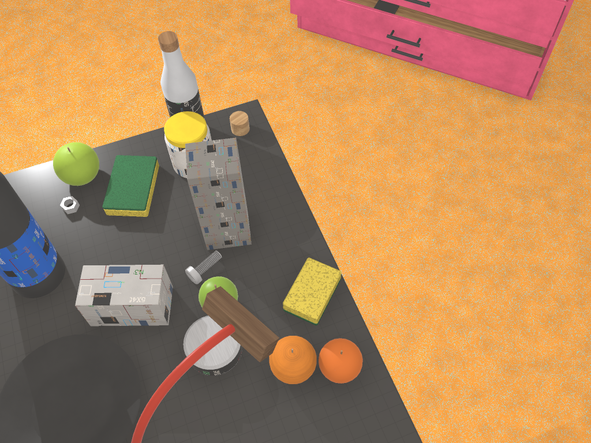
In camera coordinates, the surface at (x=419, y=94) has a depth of 213.4 centimeters.
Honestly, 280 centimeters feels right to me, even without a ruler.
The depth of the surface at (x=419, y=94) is 213.4 centimeters.
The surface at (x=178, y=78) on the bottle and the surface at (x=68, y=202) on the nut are 29.3 centimeters apart.
